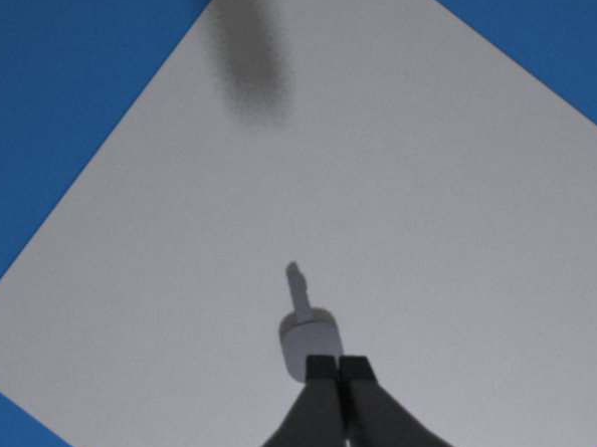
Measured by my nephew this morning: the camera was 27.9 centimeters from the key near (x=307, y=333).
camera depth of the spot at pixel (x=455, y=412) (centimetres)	28.2
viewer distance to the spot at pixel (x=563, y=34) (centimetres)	28.3
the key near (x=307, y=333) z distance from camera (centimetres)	27.9
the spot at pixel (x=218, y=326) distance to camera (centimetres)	28.4
